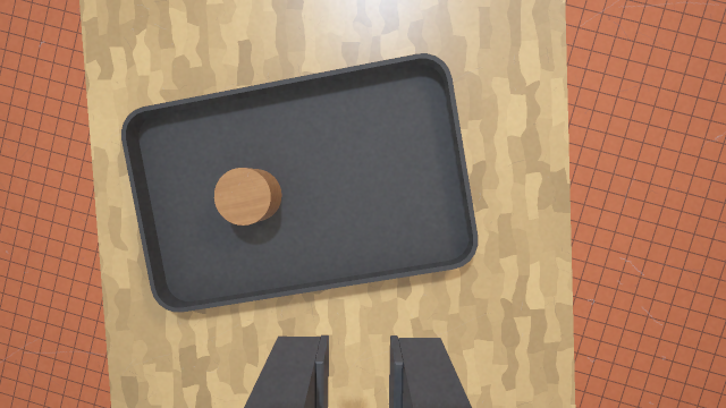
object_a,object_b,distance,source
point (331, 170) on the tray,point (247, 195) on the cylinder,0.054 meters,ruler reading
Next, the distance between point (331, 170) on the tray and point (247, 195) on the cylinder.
0.054 meters
